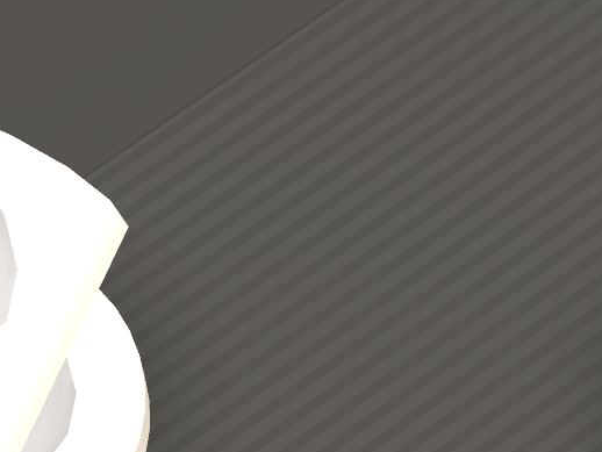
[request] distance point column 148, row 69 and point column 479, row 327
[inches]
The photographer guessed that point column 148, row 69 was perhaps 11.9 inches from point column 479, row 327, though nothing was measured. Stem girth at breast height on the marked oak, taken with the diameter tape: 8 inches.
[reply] Approximately 9.8 inches.
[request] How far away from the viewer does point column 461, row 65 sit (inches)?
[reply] Somewhere near 36.7 inches.
